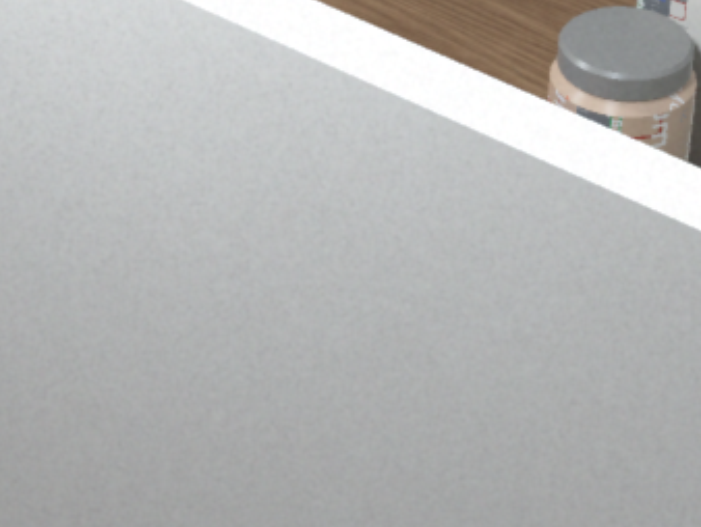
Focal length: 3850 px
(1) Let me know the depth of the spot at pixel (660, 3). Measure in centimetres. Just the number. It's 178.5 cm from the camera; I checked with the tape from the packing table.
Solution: 178.5
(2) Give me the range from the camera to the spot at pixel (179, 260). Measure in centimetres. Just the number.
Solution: 96.8
